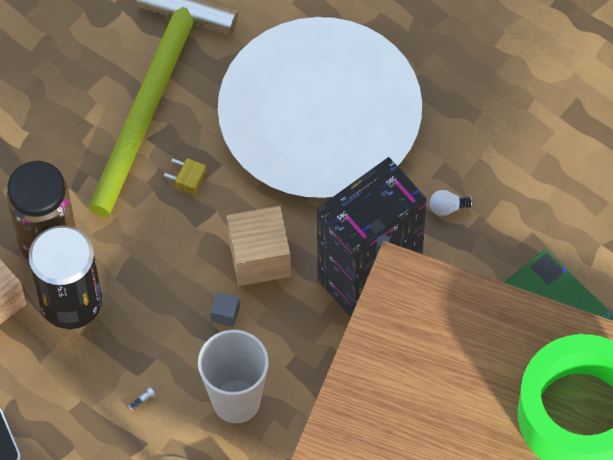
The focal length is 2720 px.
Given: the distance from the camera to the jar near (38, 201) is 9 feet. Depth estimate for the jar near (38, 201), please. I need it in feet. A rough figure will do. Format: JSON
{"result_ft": 9}
